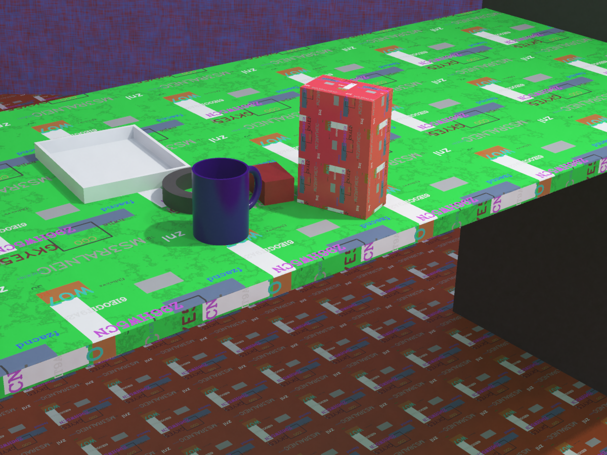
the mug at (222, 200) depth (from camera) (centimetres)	140
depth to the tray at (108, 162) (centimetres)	165
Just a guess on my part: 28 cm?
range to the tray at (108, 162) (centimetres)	165
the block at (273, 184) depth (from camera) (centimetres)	153
